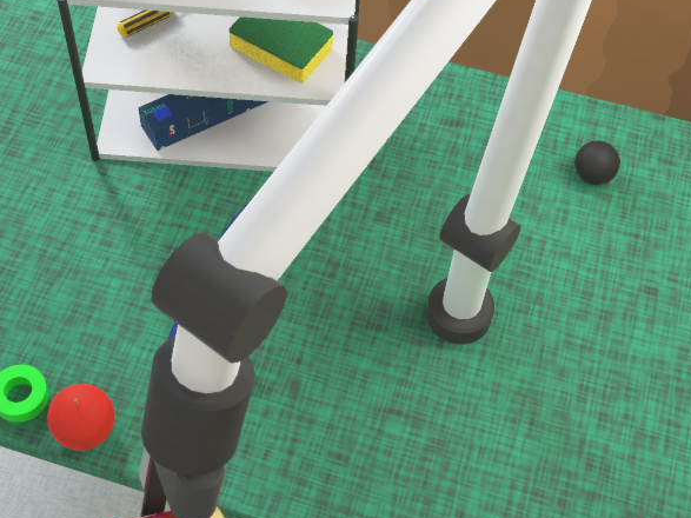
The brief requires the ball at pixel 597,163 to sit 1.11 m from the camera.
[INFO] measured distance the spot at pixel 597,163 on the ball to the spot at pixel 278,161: 0.4 m
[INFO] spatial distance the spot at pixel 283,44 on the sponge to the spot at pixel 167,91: 0.15 m
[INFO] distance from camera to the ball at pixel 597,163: 1.5 m
